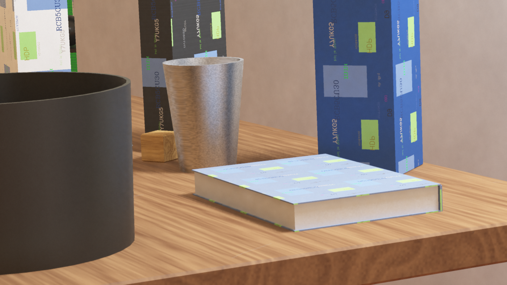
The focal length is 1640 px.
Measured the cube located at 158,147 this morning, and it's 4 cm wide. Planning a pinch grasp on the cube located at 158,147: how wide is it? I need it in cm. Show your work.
Real size = 4.0 cm, as given
There's nothing to calculate: the width is 4.0 cm.
